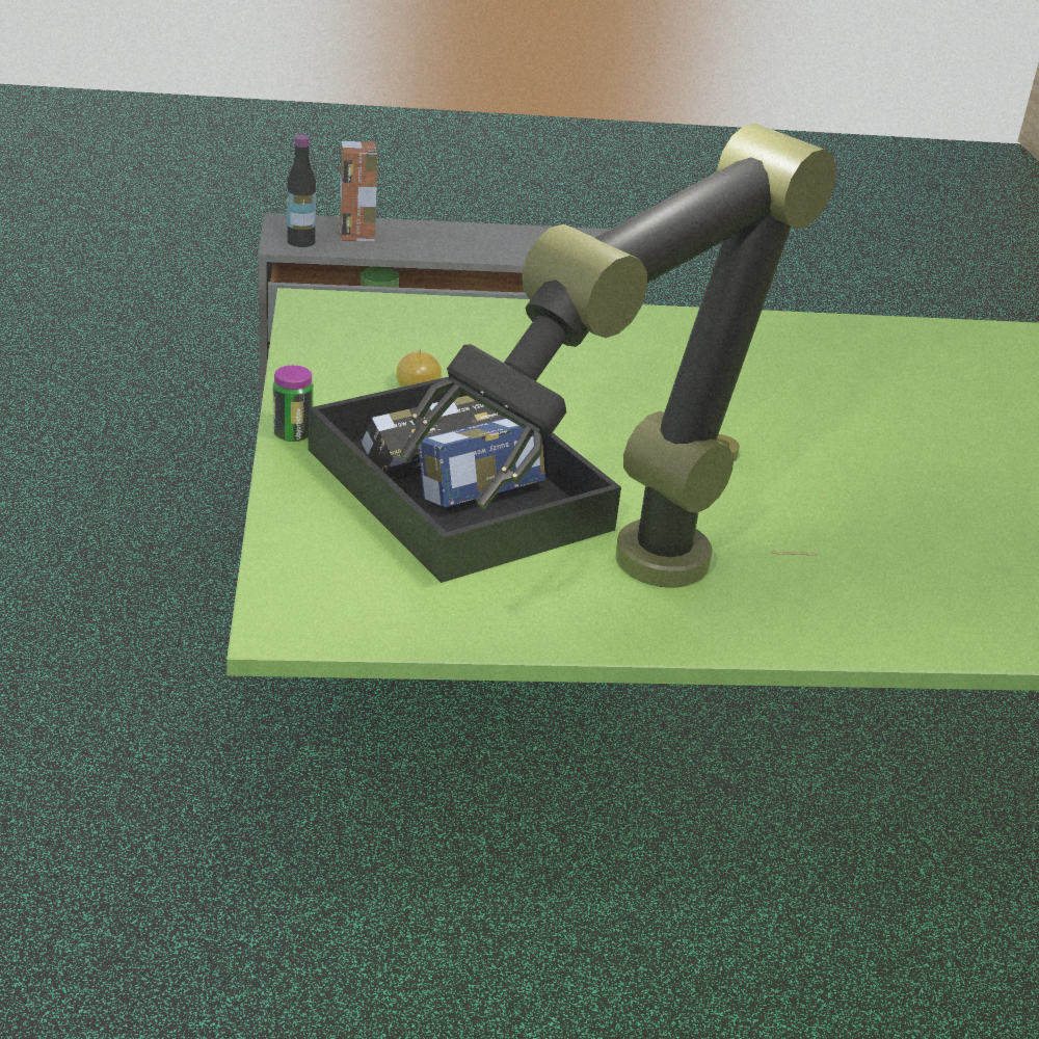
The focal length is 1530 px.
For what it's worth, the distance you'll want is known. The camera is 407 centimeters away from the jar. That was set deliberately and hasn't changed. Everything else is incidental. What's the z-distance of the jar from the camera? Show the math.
Depth = 407.0 cm (from the question)
There's nothing to calculate: the depth is 407.0 cm.
